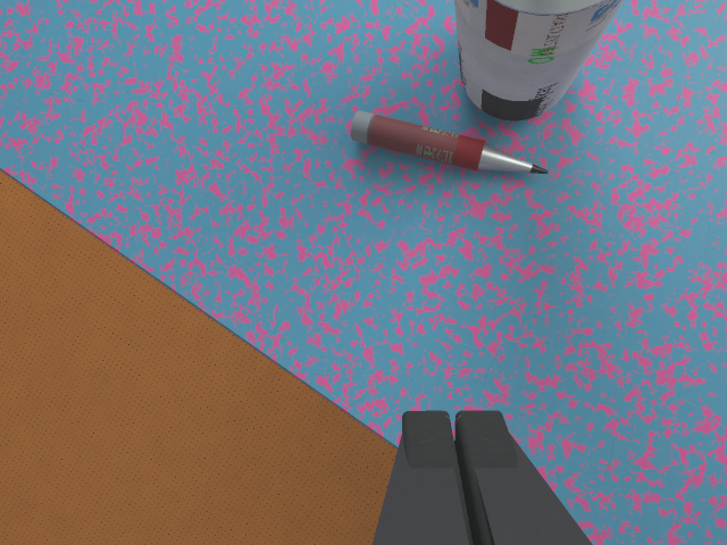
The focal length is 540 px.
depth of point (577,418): 26 centimetres
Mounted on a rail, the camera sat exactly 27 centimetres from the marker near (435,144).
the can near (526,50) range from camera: 17 centimetres
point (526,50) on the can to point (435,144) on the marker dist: 10 centimetres
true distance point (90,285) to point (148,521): 55 centimetres
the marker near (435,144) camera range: 27 centimetres
